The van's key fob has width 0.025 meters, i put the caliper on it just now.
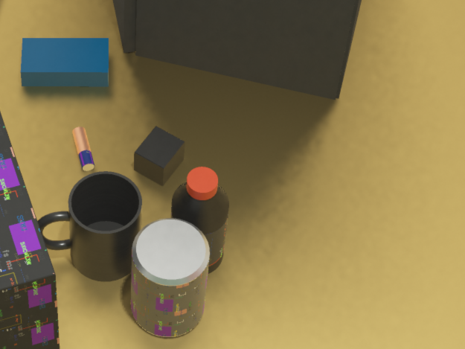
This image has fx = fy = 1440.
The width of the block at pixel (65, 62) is 0.06 meters.
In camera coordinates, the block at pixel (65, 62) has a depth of 1.62 meters.
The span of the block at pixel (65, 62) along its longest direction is 0.1 meters.
